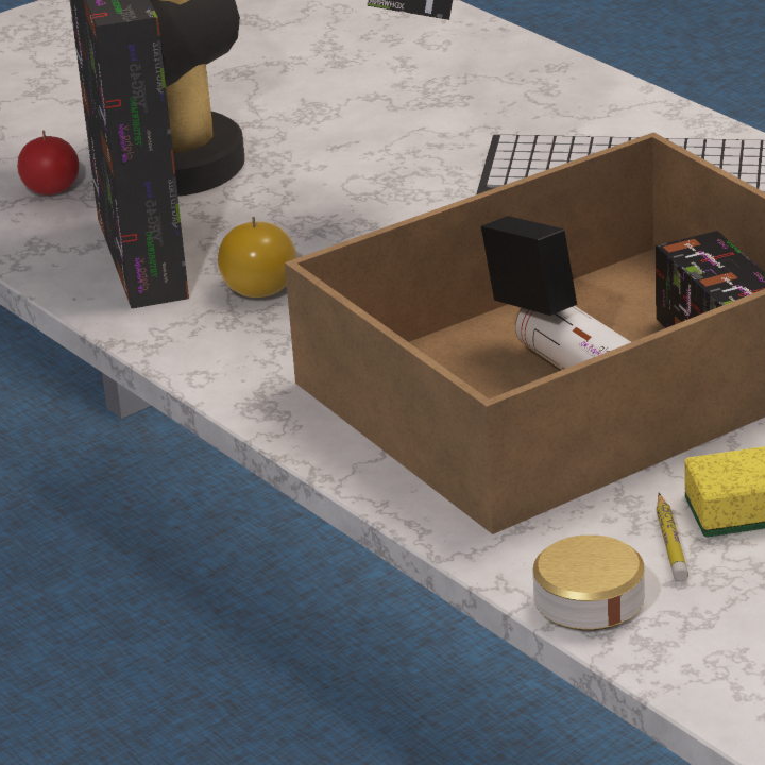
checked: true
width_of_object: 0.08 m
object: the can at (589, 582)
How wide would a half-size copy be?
0.04 m
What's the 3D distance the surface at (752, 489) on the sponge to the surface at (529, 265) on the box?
0.3 m
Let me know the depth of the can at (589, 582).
1.94 m
